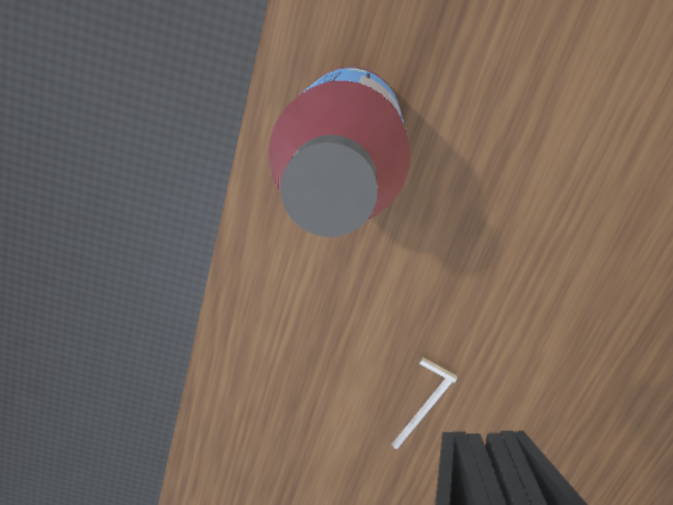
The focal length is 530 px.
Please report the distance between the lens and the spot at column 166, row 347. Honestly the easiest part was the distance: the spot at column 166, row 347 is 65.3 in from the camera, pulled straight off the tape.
65.3 in.
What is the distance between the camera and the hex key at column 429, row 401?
Roughly 16.9 in.
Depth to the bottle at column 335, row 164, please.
Roughly 7.3 in.
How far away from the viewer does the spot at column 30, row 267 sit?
Roughly 62.4 in.
